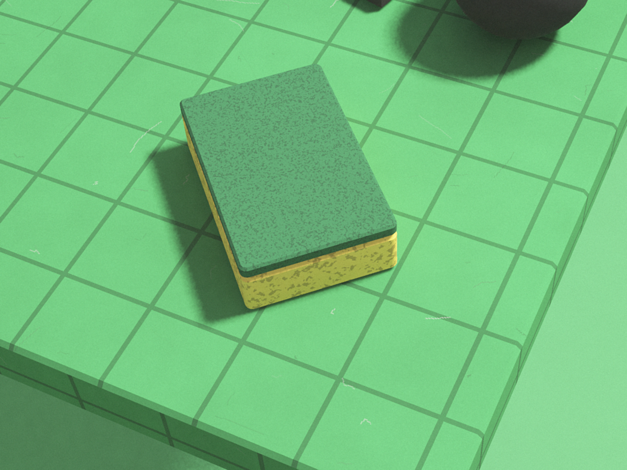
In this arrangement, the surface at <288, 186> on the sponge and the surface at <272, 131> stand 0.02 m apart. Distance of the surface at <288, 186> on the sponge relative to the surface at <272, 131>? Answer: I get 0.02 m.
